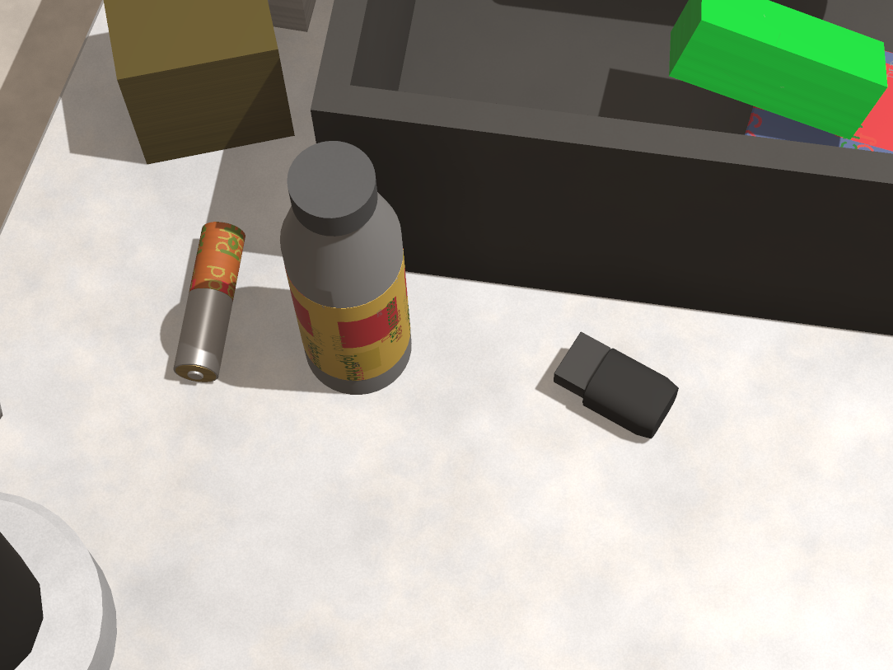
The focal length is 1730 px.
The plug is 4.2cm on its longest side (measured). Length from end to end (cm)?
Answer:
4.2
